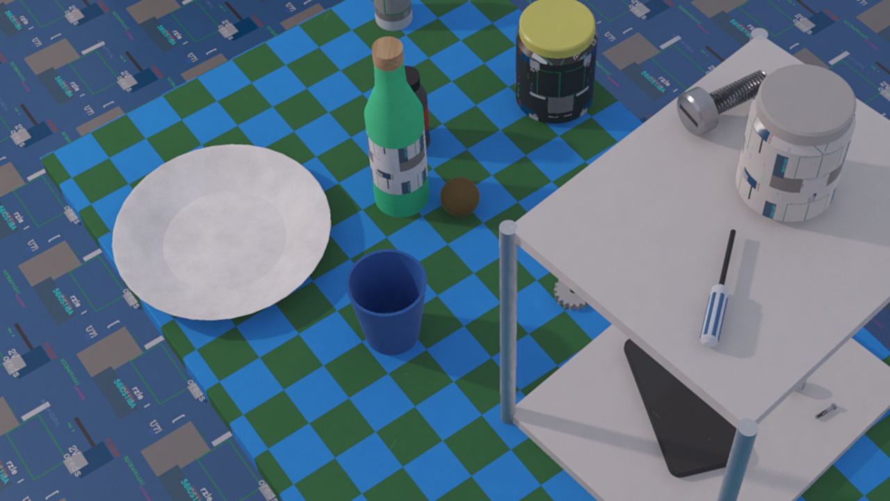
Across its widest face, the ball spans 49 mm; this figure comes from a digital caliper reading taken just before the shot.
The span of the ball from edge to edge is 49 mm.
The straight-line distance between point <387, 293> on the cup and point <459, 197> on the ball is 166 mm.
